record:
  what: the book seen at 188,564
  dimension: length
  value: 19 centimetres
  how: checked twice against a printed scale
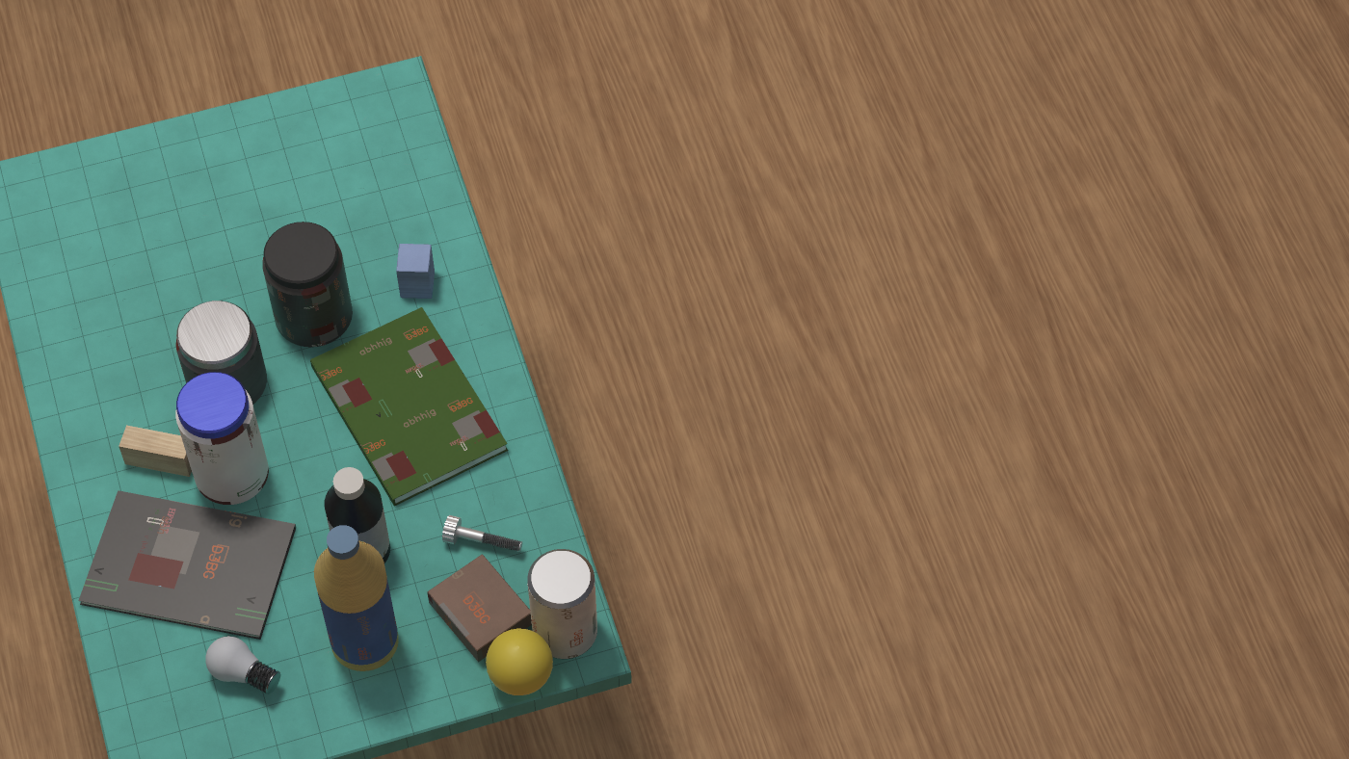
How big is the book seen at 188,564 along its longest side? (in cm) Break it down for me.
Actual size ≈ 19.0 cm, as given
Answer: 19.0 cm
